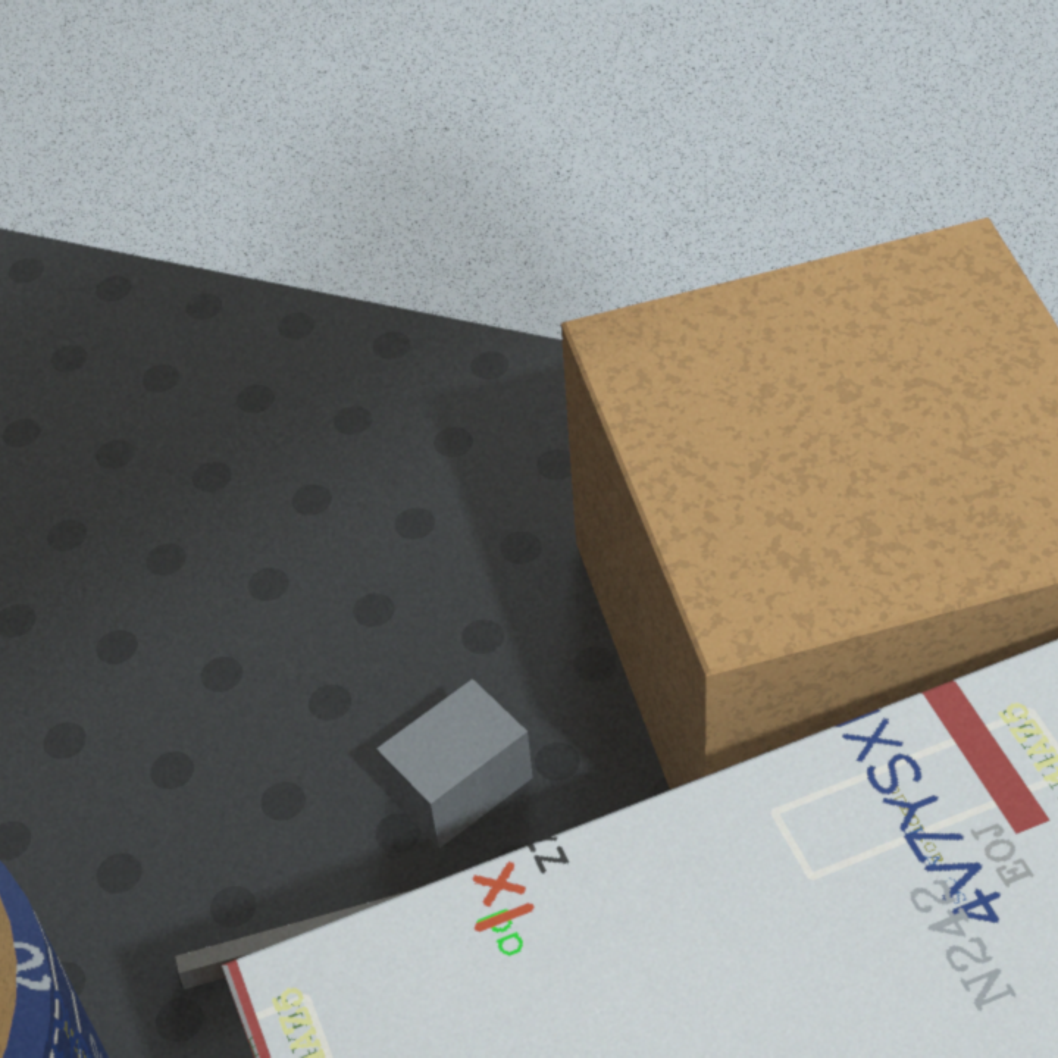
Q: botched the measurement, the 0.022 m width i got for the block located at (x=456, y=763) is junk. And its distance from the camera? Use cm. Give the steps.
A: Actual span ≈ 3.0 cm
Opposite edges: (399, 805), (512, 719)
Apparent span = √((512 − 399)² + (805 − 719)²) = 142 px
Focal length ≈ 2050 px
Depth = focal length × actual span ÷ apparent span = 2050 × 3.0 ÷ 142 = 43.3 cm
